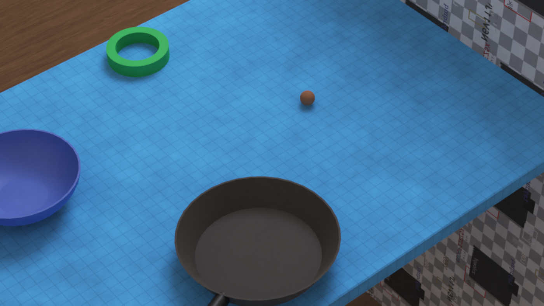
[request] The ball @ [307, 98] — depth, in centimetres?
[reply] 203 cm.
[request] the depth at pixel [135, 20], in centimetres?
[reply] 362 cm.
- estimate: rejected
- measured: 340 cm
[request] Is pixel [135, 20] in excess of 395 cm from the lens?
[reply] No.
